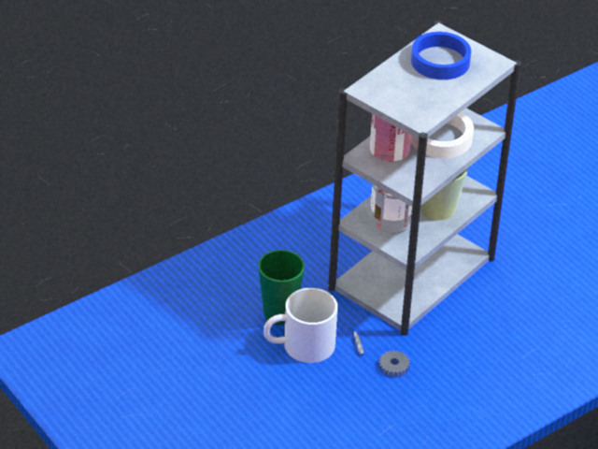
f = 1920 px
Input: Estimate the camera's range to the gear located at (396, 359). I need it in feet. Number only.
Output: 10
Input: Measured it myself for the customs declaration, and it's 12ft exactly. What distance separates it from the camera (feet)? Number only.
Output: 12
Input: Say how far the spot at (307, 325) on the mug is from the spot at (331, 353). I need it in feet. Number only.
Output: 0.4
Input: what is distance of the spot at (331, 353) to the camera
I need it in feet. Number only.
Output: 12.1
